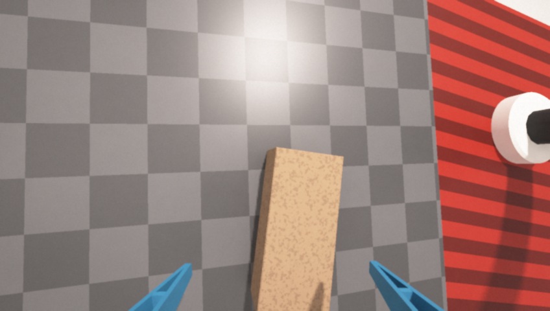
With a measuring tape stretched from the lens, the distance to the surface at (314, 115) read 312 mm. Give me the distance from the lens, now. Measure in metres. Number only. 0.312
